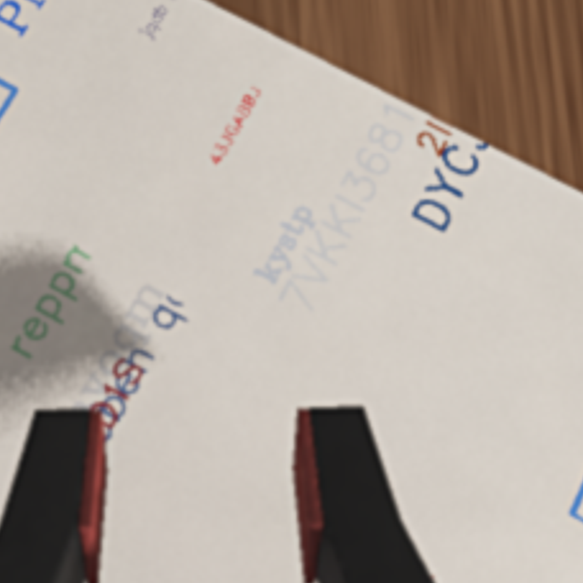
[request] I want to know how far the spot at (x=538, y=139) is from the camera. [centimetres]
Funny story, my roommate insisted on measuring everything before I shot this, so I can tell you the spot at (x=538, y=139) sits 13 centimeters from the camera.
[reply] It's 13 centimeters away.
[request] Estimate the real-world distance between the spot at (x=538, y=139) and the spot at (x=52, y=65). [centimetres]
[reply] It comes to 6.2 centimeters.
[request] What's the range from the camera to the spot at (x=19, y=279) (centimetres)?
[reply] 11.9 centimeters from the camera.
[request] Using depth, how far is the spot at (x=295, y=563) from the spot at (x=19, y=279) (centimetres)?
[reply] 4.6 centimeters
